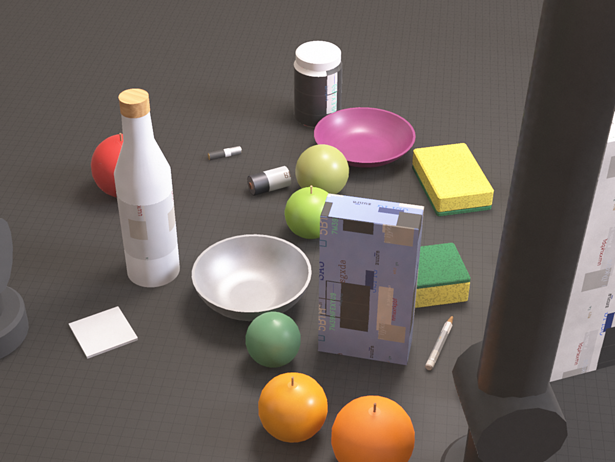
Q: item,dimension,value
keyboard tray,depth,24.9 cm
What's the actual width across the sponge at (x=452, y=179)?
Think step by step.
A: Distance: about 130.1 cm
Endpoints: (420, 183), (484, 175)
Apparent span = sqrt((484 - 420)^2 + (183 - 175)^2) = 64 px
Focal length: about 1030 px
Real span = distance * apparent span / focal length = 130.1 * 64 / 1030 = 8.1 cm
